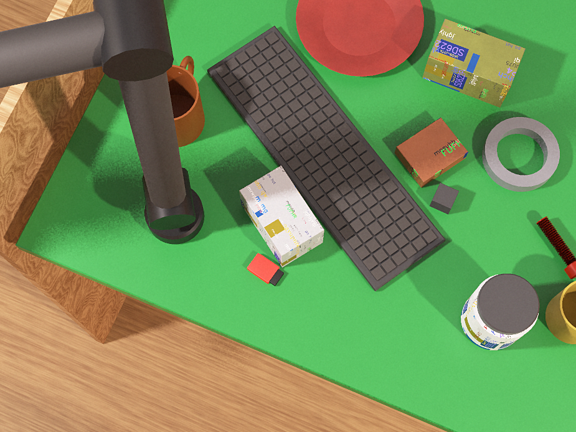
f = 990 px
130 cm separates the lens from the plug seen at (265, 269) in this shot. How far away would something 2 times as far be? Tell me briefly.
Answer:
That would be 260 cm.
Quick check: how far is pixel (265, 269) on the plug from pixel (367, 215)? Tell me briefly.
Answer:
I get 15 cm.
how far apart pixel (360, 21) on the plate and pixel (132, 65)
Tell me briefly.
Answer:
I get 66 cm.
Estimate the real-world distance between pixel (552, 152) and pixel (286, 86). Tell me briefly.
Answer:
37 cm
